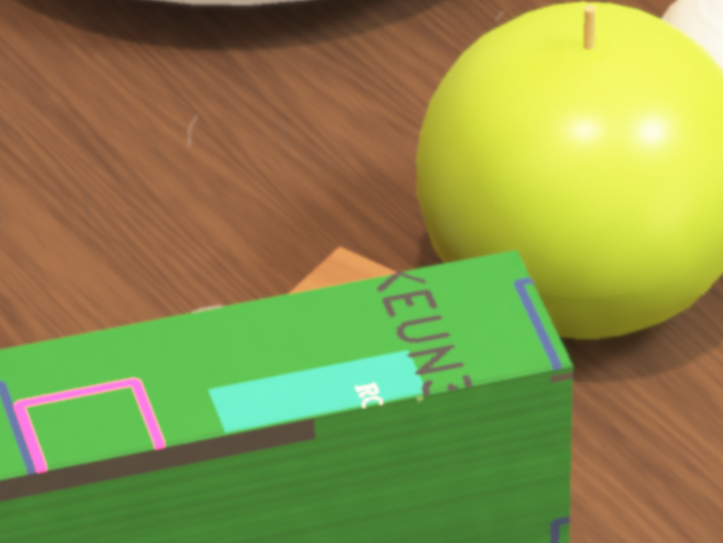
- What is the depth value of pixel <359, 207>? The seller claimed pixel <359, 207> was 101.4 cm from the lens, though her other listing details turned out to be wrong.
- 125.8 cm.
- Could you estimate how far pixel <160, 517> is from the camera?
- 107.1 cm.
